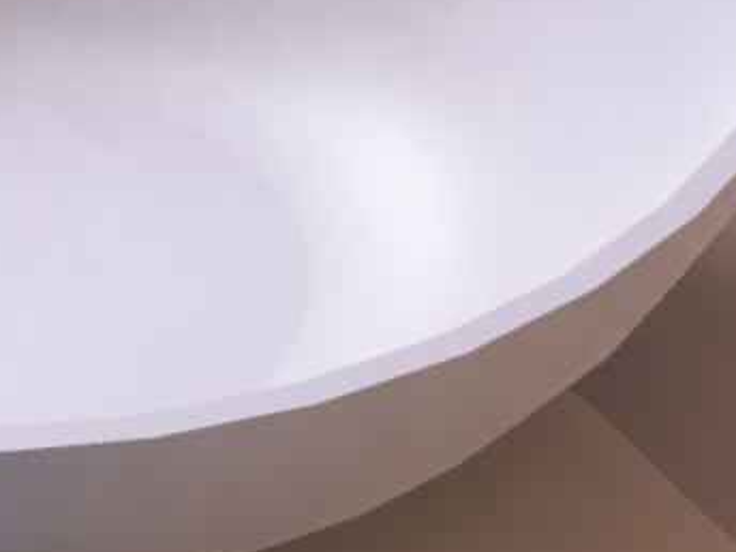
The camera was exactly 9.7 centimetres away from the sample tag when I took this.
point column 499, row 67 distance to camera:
52.8 centimetres
